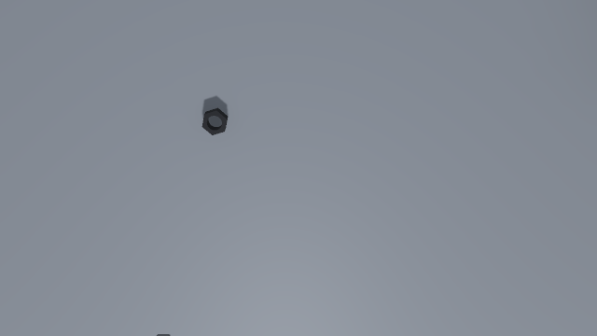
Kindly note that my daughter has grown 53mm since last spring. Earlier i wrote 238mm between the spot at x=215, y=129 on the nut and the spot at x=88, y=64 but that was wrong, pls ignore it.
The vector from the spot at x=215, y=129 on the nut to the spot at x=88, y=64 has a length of 57mm.
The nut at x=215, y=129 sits 184mm from the camera.
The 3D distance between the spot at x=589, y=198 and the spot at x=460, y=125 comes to 79mm.
